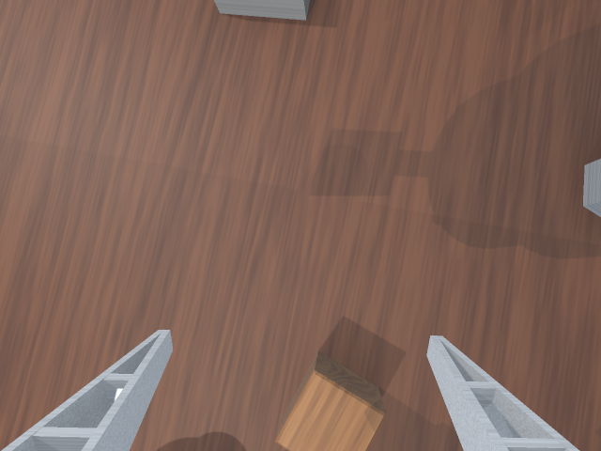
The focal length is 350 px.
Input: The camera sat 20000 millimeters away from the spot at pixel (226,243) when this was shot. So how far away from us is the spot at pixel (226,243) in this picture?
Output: I think there's been a mix-up: it looks like 206 millimeters, not 20000 millimeters.
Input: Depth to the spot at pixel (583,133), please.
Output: around 191 millimeters
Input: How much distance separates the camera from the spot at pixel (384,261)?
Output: around 195 millimeters
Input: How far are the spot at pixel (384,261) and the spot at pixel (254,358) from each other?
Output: around 90 millimeters
